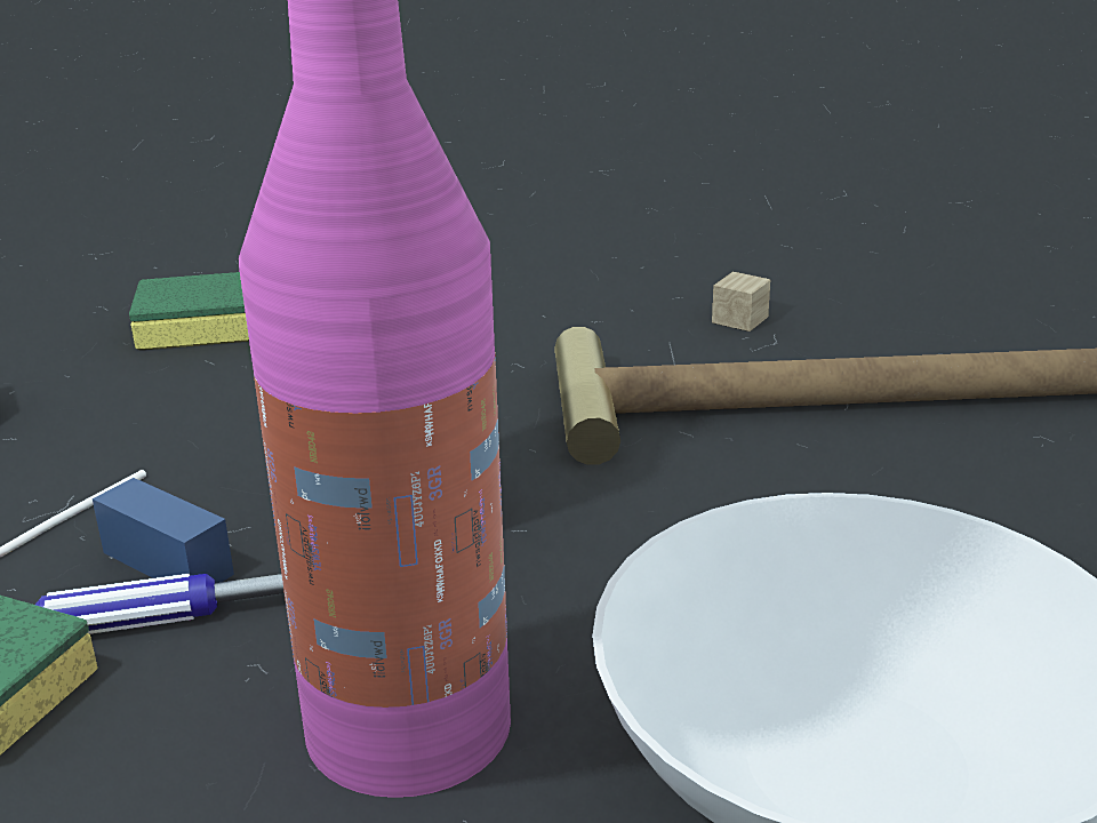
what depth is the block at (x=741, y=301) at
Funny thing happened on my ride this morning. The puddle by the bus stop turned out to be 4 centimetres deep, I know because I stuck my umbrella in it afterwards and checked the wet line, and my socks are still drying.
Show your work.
Real size ≈ 3.4 cm
Edges: (713, 299), (768, 303)
Size in pixels = √((768 − 713)² + (303 − 299)²) = 55 px
Focal length ≈ 1290 px
Distance from the camera = focal length × real size ÷ size in pixels = 1290 × 3.4 ÷ 55 = 79.7 cm
